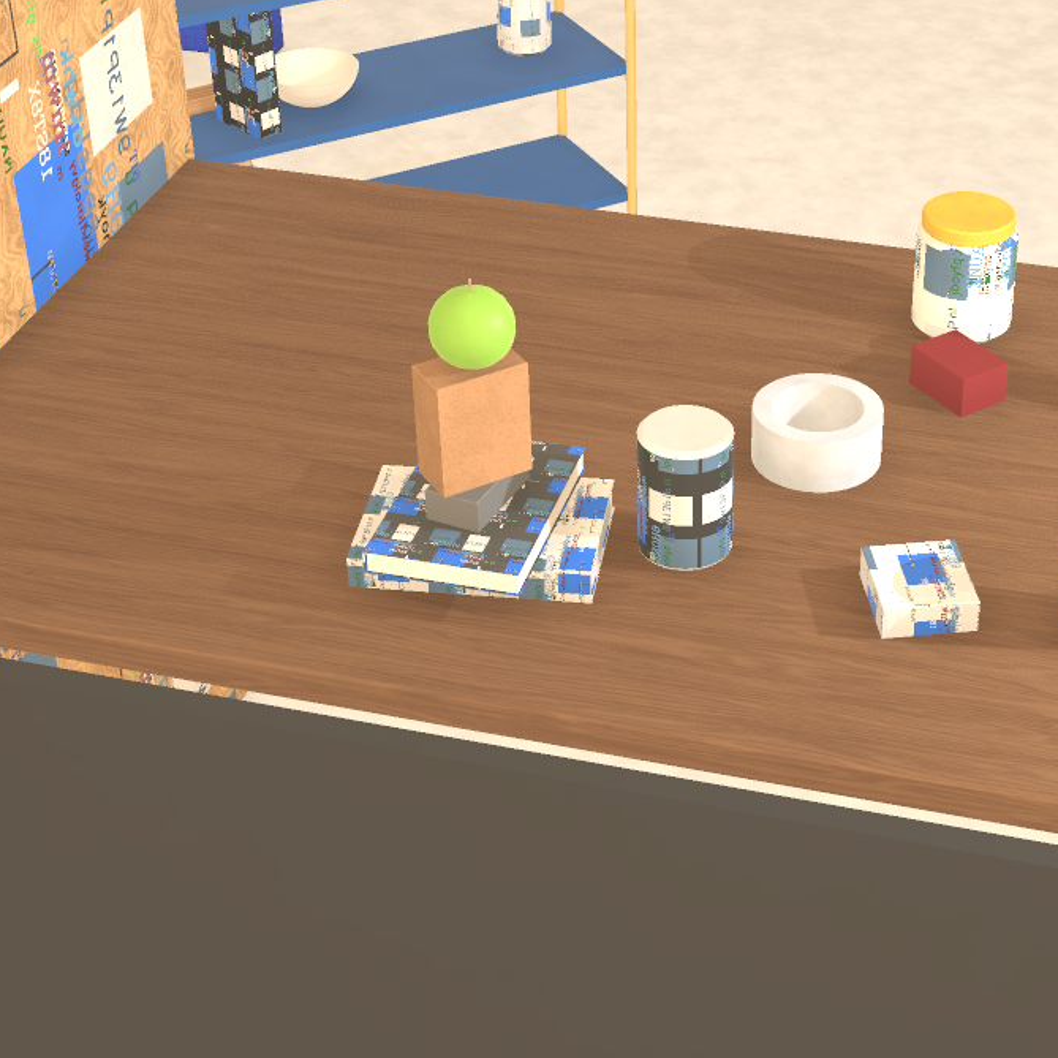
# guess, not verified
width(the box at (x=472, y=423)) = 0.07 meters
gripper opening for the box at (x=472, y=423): 0.08 meters.
